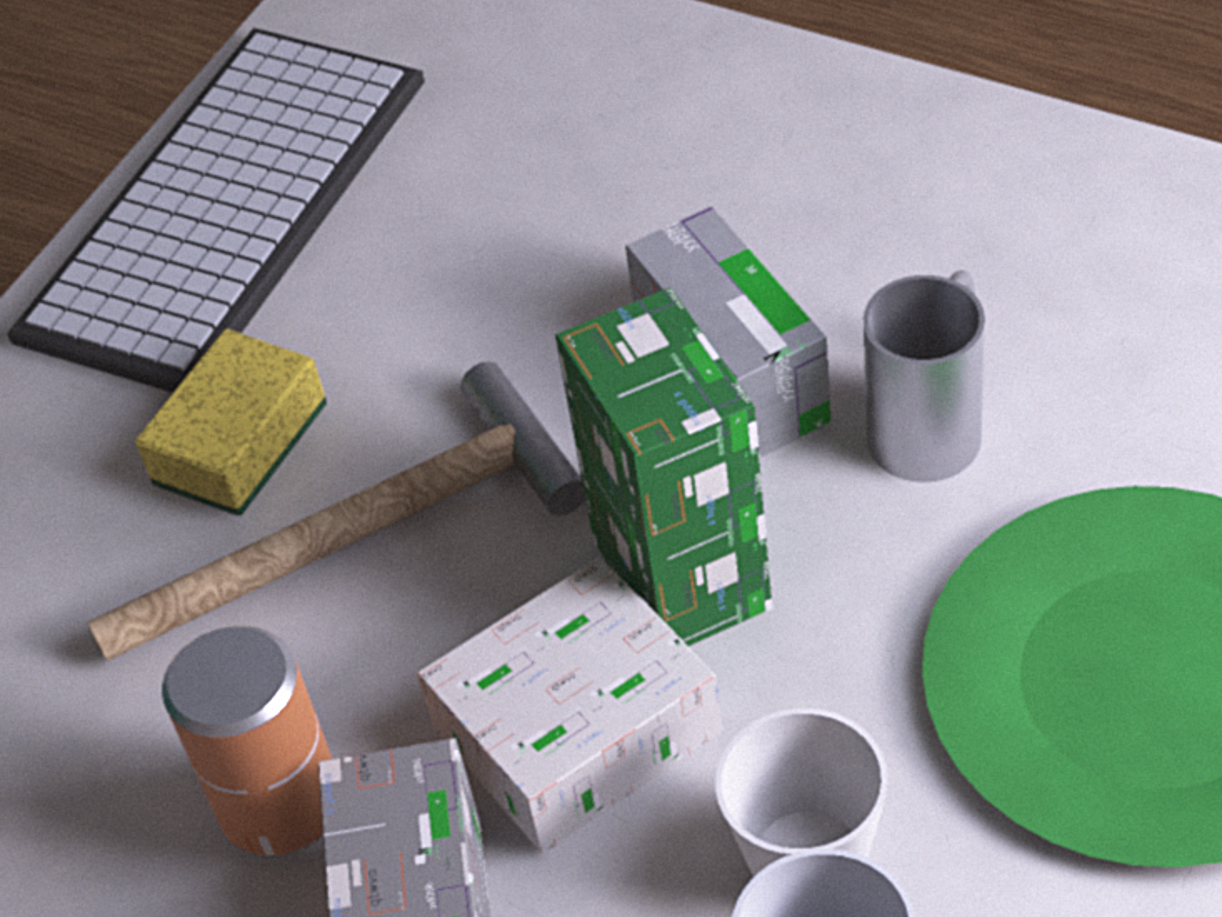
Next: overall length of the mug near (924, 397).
approx. 0.118 metres
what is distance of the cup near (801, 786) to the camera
approx. 1.229 metres
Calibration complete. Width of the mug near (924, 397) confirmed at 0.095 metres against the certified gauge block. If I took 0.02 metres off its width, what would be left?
0.075 metres
